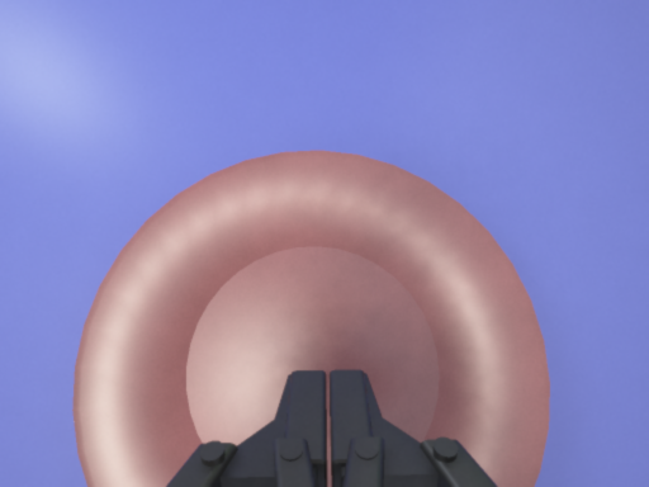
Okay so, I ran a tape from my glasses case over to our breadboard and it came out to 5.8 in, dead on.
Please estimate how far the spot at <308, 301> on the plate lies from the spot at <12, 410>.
Somewhere around 5.4 in.

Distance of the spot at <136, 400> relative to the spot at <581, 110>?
~9.6 in

